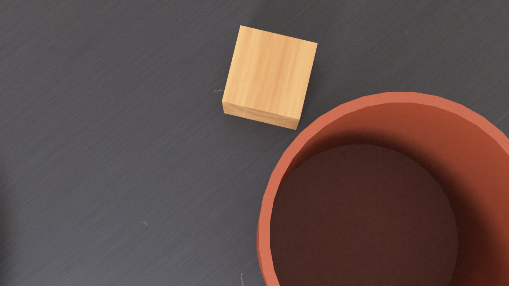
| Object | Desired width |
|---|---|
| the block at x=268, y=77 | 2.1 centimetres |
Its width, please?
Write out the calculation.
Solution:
Depth ~ 34.1 cm
Edge pixels: (229, 68), (307, 86)
Apparent size = sqrt((307 - 229)**2 + (86 - 68)**2) = 80 px
Focal length ~ 950 px
Physical size = depth * apparent size / focal length = 34.1 * 80 / 950 = 2.9 cm
